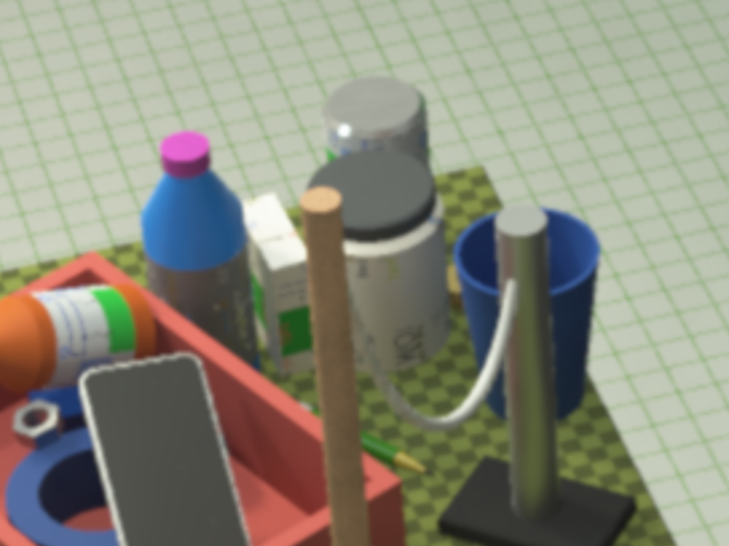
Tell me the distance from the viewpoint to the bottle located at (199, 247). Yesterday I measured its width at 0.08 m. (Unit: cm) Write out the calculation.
Actual size = 8.0 cm (as stated)
Edges: (145, 261), (249, 249)
Apparent size = √((249 − 145)² + (261 − 249)²) = 105 px
Focal length ≈ 4480 px
Distance = focal length × actual size / apparent size = 4480 × 8.0 / 105 = 341.3 cm
